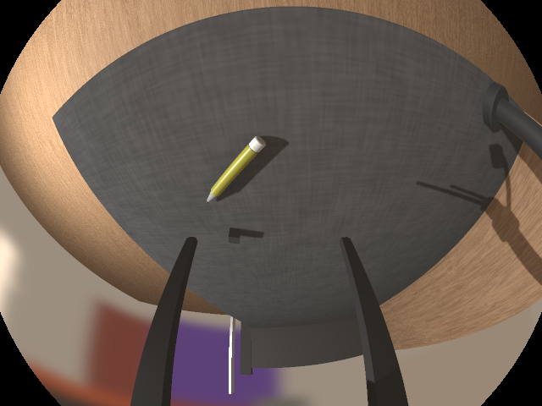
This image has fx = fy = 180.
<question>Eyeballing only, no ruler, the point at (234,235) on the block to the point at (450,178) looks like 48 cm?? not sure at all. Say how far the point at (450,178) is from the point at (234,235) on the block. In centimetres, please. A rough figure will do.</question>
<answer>Approx. 42 cm.</answer>
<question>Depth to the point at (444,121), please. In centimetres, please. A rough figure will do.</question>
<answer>Approx. 15 cm.</answer>
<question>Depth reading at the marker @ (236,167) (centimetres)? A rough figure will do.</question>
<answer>Approx. 20 cm.</answer>
